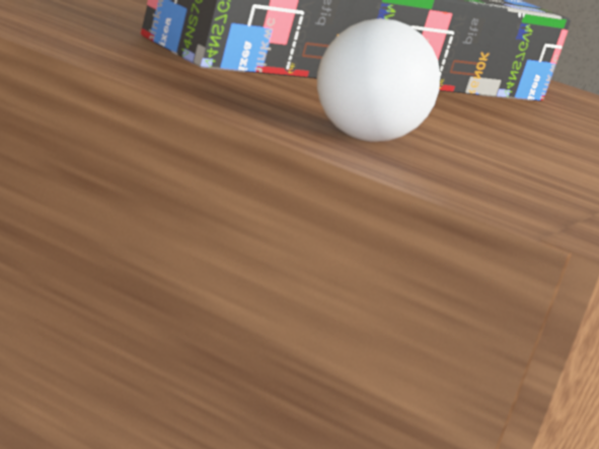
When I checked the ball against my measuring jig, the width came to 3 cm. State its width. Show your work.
Actual size = 3.0 cm (as stated)
So the width is 3.0 cm.
